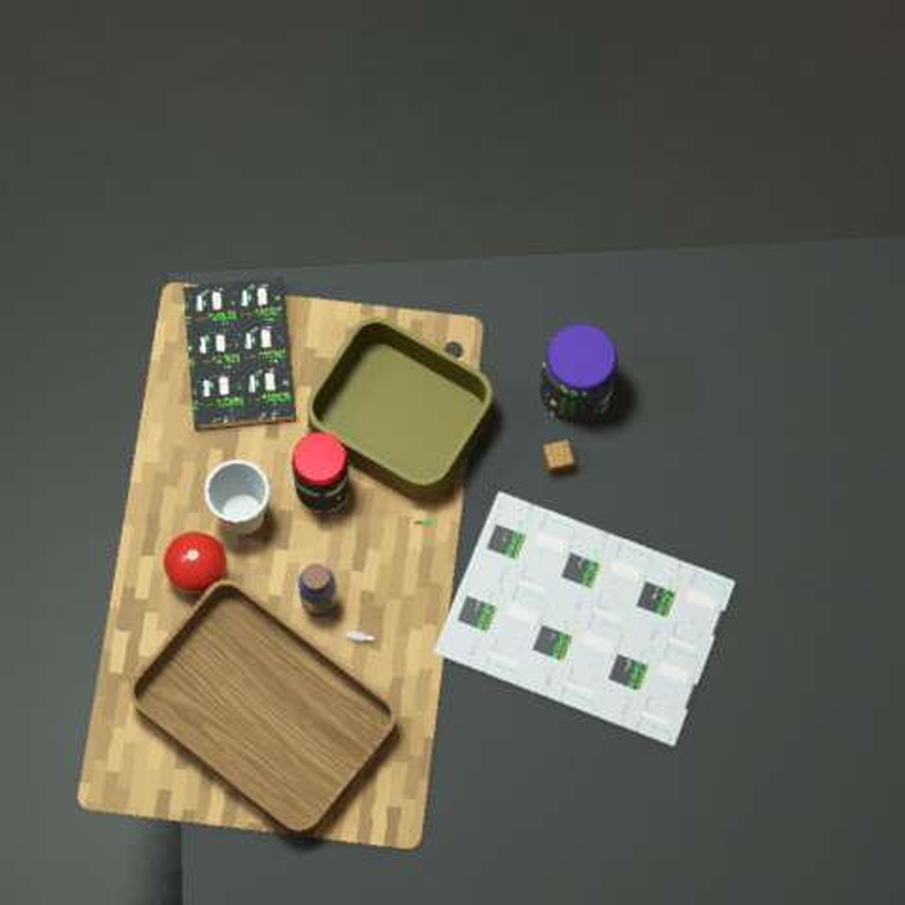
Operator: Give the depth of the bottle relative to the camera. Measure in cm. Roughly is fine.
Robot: 276 centimeters
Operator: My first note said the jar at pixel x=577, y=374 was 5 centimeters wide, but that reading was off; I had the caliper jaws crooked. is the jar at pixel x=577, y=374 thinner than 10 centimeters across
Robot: yes
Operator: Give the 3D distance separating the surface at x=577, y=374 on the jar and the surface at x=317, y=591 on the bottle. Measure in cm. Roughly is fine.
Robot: 39 centimeters
